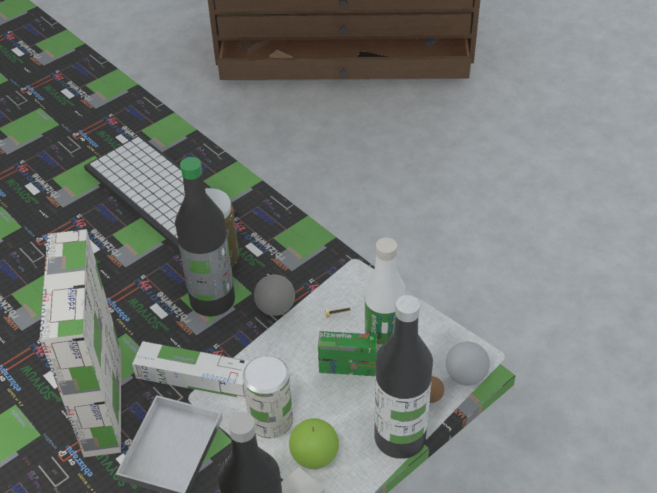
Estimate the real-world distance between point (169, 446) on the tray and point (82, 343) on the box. 0.27m
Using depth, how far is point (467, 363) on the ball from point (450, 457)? 0.89m
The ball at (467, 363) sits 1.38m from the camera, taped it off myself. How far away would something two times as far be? 2.76m
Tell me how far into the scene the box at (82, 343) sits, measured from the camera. 1.18m
